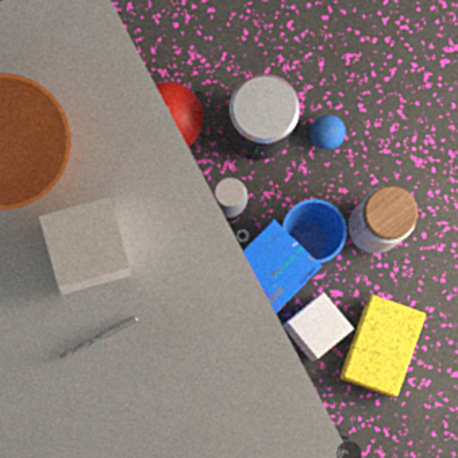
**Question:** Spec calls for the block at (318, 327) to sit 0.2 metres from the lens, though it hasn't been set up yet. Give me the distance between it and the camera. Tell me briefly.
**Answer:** Estimated at 1.6 metres.

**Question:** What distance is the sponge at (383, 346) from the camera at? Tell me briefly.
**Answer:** The sponge at (383, 346) sits about 1.6 metres away.

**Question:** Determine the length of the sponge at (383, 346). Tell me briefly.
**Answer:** Maybe 0.1 metres.

